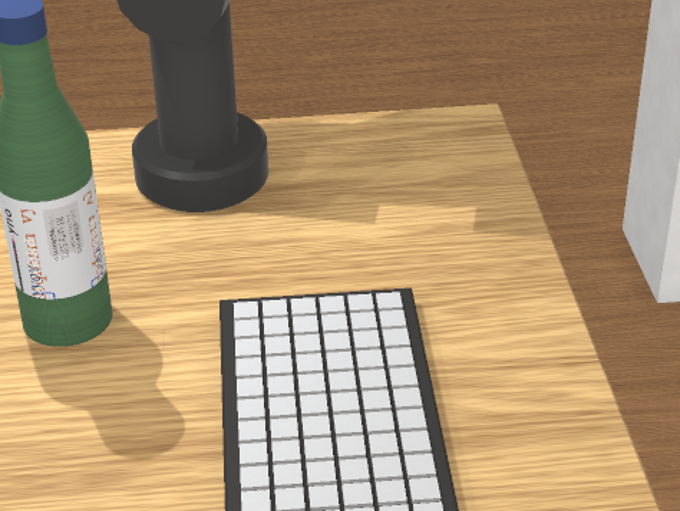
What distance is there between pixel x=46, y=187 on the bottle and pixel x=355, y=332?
Roughly 215 millimeters
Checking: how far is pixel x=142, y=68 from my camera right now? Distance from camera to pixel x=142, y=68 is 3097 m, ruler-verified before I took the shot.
About 3097 millimeters, going by the photo. Is 3097 m a typo?
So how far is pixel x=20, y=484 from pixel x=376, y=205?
Roughly 354 millimeters
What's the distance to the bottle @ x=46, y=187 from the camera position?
Roughly 835 millimeters
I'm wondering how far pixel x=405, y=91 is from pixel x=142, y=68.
Roughly 597 millimeters
